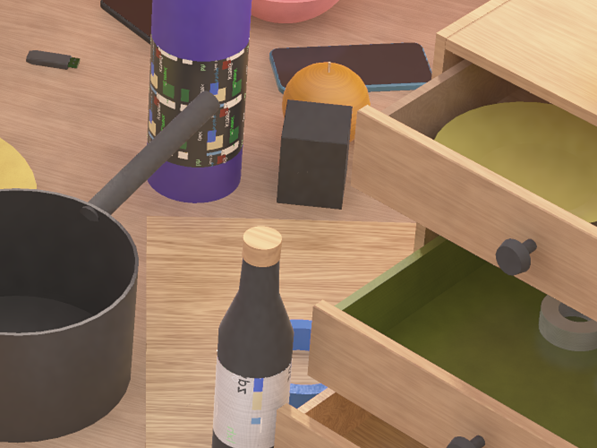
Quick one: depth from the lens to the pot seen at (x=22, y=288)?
about 2.63 metres
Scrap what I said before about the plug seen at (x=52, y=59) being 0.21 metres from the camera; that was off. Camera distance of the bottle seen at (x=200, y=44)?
about 2.67 metres
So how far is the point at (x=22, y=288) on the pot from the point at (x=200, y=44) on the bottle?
about 0.27 metres
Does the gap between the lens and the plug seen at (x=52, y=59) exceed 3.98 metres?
no
